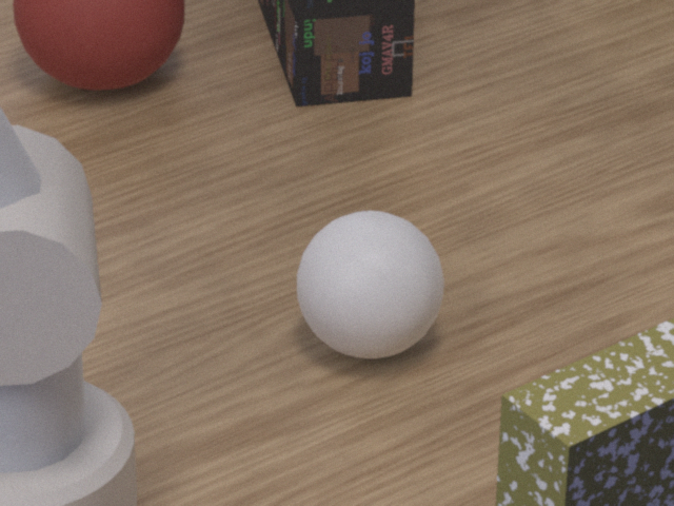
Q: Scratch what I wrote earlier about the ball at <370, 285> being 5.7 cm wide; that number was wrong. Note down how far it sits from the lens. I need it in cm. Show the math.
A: Physical size ≈ 5.5 cm
Endpoints: (297, 284), (442, 284)
Size in the image = 442 − 297 = 145 px
Focal length ≈ 2410 px
Distance = focal length × physical size ÷ size in the image = 2410 × 5.5 ÷ 145 = 91.4 cm
